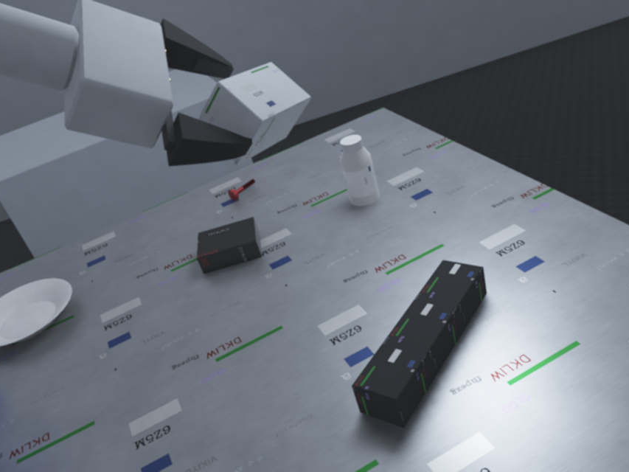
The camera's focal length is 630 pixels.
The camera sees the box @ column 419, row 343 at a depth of 23.8 in.
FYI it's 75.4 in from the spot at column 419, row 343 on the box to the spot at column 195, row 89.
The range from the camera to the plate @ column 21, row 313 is 35.7 in.
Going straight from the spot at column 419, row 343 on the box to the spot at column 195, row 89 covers 75.4 in.
